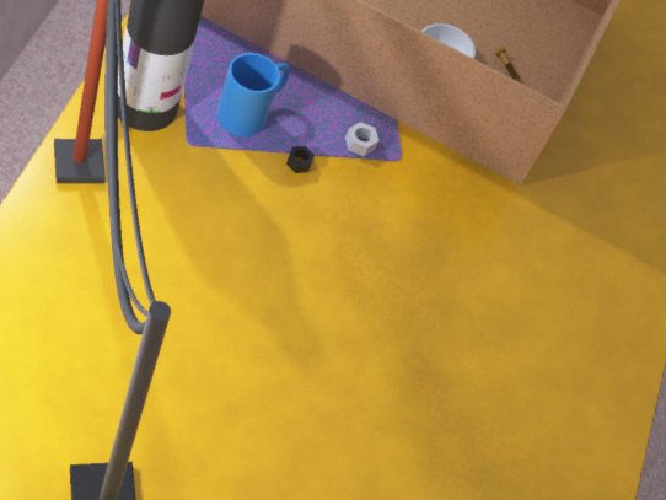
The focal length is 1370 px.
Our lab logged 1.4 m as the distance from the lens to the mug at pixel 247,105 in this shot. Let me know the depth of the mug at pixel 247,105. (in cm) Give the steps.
Depth = 140.0 cm (from the question)
No estimate is needed, so the answer is 140.0 cm.
